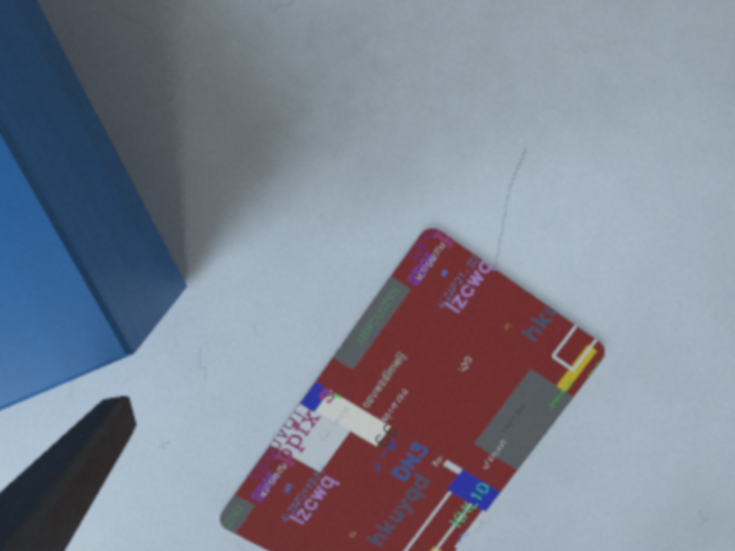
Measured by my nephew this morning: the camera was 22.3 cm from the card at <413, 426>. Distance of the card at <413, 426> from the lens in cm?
22.3
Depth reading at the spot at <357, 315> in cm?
21.4
